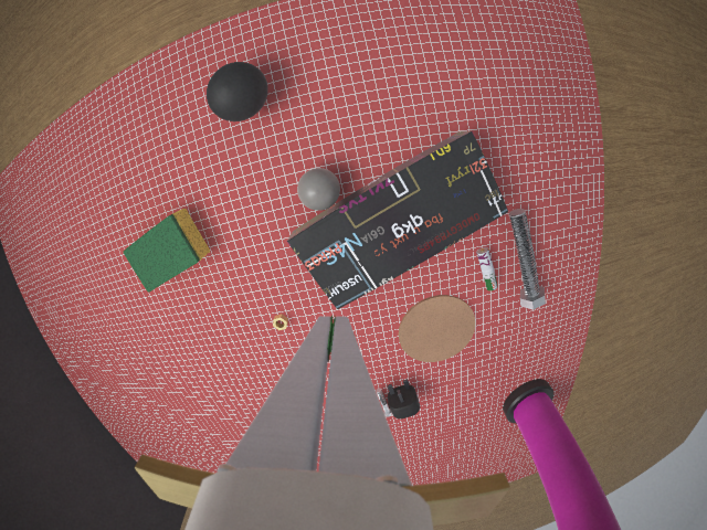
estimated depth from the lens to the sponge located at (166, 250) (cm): 28.4
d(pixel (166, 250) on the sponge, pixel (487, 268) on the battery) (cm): 34.6
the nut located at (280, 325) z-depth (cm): 35.5
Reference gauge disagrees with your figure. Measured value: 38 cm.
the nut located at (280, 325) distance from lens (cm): 38
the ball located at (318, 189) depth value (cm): 27.9
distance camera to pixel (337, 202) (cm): 32.4
